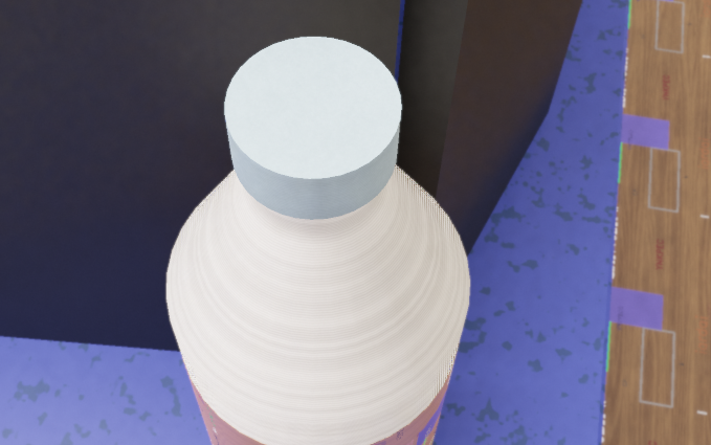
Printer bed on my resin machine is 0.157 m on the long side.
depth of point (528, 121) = 0.38 m.
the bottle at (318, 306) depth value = 0.191 m.
